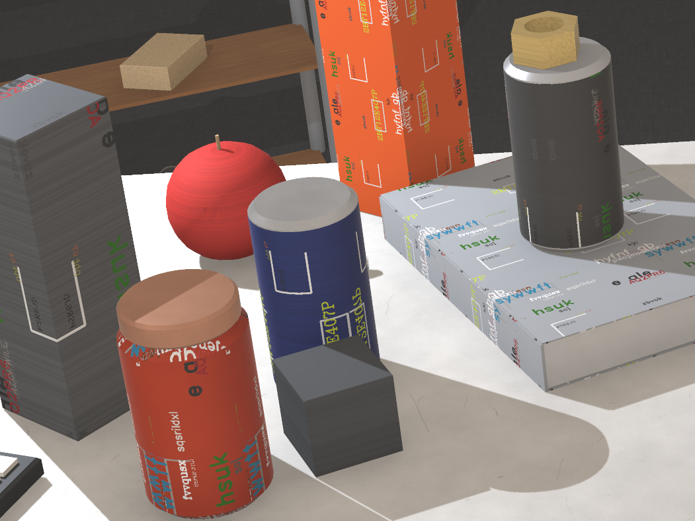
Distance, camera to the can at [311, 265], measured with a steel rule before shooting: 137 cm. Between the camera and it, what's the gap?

According to the information above, 137 cm.

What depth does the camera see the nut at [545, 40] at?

The depth is 142 cm.

